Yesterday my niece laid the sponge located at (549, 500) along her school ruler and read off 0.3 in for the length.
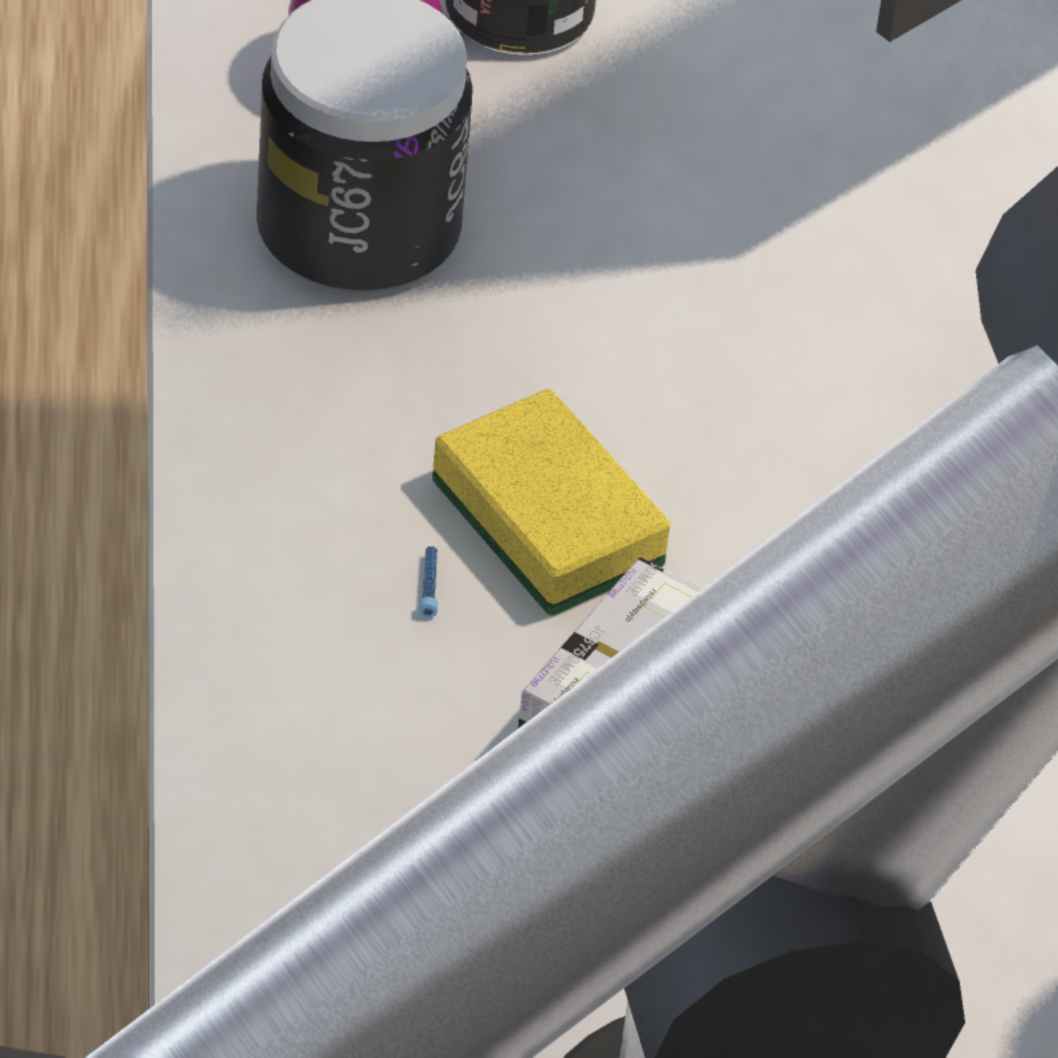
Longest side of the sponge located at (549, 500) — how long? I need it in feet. I think there's been a mix-up: it looks like 0.3 ft, not 0.3 in.
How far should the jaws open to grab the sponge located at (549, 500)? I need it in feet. about 0.2 ft
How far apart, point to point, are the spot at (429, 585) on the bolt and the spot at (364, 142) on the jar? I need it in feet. about 0.6 ft
